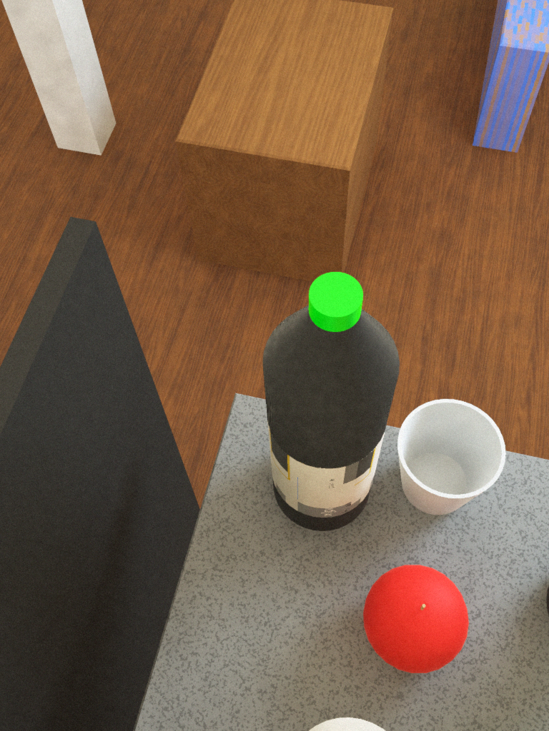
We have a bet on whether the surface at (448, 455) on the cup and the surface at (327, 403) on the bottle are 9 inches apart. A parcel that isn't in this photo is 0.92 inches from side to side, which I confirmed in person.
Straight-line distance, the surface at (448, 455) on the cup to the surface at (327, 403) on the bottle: 11 inches.
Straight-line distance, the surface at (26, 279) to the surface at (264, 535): 52 inches.
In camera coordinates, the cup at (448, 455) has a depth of 28 inches.
